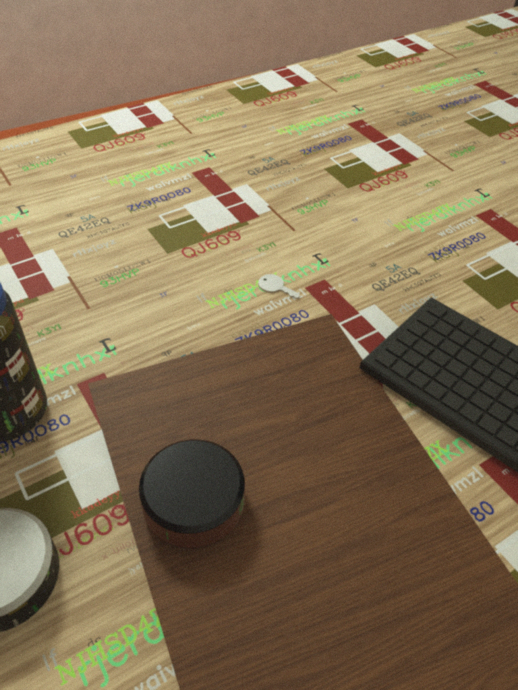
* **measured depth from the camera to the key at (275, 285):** 71 cm.
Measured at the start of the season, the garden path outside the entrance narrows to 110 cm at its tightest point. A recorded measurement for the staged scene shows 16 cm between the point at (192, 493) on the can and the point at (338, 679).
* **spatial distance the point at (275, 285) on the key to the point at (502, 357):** 24 cm.
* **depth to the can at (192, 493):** 47 cm.
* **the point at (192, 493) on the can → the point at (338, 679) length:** 16 cm.
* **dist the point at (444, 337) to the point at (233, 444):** 24 cm.
